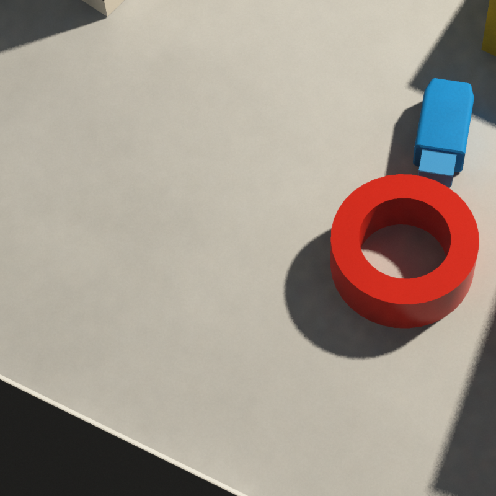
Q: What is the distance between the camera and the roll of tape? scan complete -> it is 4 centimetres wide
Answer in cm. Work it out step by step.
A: Physical size ≈ 4.0 cm (given)
Opposite edges: (330, 251), (477, 251)
Size in pixels = 477 − 330 = 147 px
Focal length ≈ 1480 px
Distance from the camera = focal length × physical size ÷ size in pixels = 1480 × 4.0 ÷ 147 = 40.3 cm
